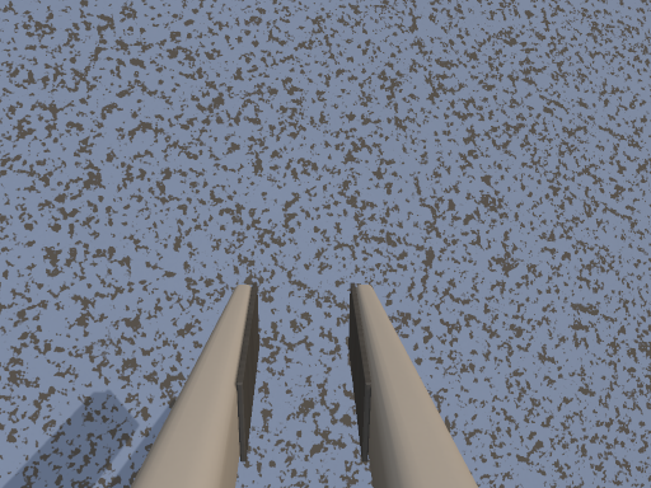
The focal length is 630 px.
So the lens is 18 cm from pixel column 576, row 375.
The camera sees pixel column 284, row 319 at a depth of 16 cm.
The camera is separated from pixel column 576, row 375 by 18 cm.
